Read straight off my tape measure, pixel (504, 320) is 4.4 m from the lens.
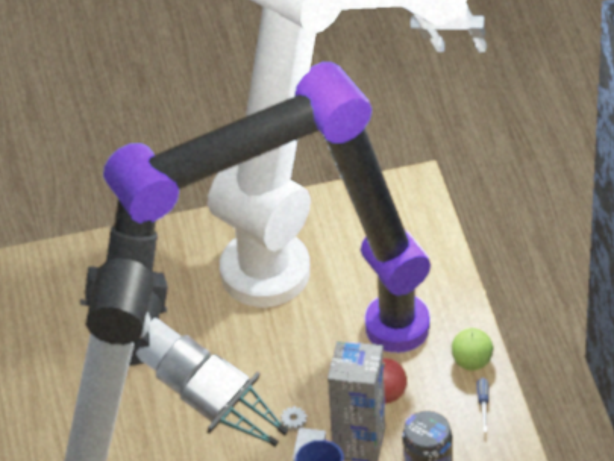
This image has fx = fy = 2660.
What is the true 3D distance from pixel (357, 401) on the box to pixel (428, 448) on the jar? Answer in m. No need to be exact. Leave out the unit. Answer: 0.1
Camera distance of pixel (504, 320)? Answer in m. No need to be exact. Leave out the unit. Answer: 4.4
